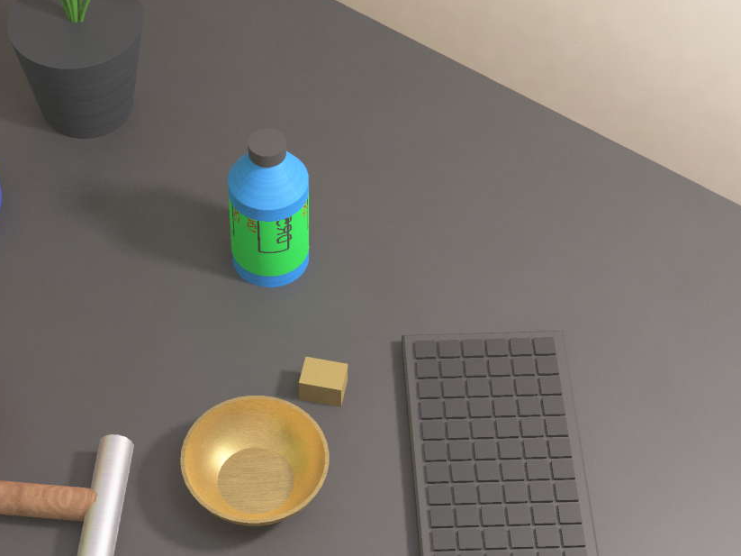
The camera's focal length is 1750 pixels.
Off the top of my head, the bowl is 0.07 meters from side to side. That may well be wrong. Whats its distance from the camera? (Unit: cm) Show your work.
True size ≈ 11.1 cm
Endpoints: (180, 460), (328, 460)
Apparent size = 328 − 180 = 148 px
Depth = focal length × true size / apparent size = 1750 × 11.1 / 148 = 131.2 cm
